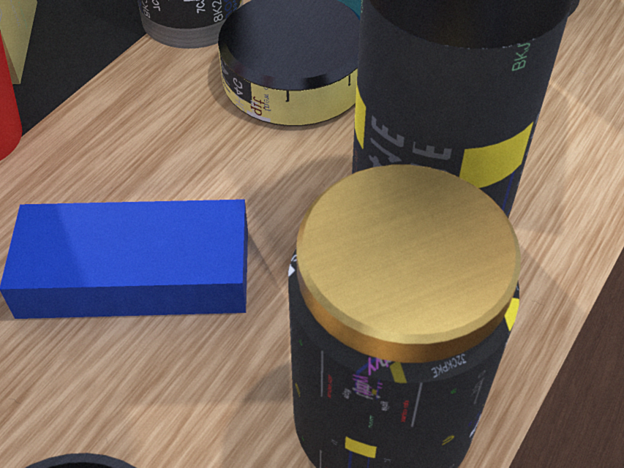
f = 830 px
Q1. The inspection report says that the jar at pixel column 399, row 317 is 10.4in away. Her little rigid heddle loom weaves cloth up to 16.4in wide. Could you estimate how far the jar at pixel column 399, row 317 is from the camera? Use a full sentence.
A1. The jar at pixel column 399, row 317 sits 10.4in from the camera.

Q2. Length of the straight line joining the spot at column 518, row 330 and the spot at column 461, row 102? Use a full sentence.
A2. The 3D distance between the spot at column 518, row 330 and the spot at column 461, row 102 comes to 5.7in.

